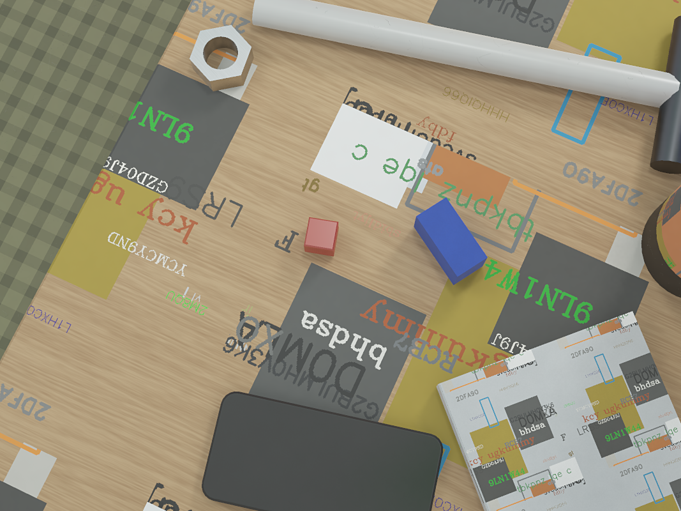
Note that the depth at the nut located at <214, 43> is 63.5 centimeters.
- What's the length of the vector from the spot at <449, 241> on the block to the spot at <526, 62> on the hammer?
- 11 centimeters
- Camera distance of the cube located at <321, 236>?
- 60.4 centimeters
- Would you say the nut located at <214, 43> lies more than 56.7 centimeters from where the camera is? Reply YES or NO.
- YES
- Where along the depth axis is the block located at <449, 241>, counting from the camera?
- 59.5 centimeters
